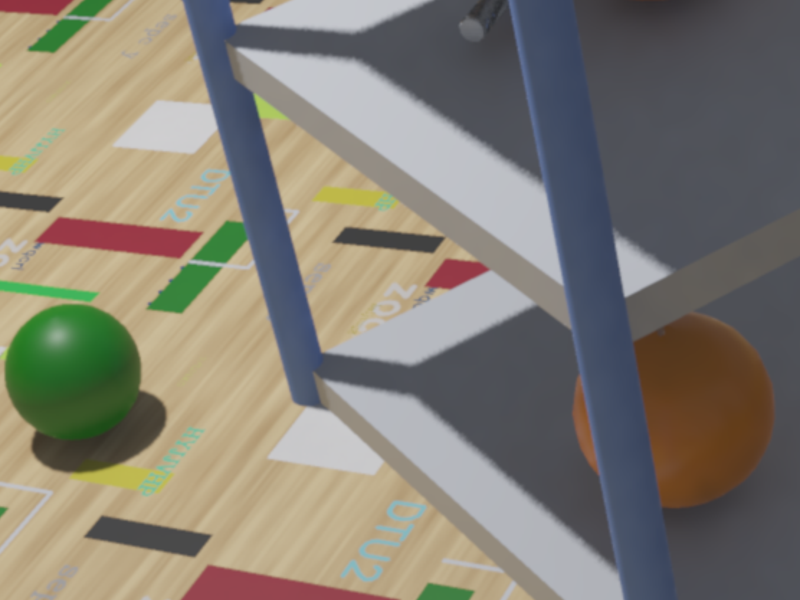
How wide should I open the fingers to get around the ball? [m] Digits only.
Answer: 0.055
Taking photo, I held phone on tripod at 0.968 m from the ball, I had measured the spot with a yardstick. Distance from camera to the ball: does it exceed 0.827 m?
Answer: yep
